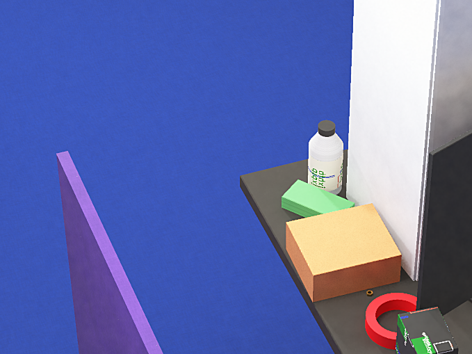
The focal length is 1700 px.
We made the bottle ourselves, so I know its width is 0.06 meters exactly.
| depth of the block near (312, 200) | 3.06 meters |
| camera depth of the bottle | 3.04 meters |
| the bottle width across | 0.06 meters |
